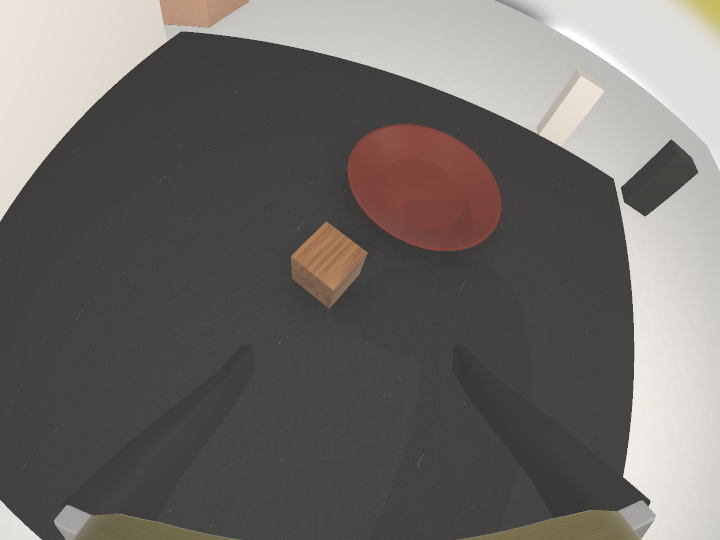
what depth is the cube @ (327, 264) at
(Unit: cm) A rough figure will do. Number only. 24
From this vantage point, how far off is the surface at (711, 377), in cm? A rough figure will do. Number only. 131
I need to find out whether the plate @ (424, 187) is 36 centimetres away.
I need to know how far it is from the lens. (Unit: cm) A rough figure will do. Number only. 34
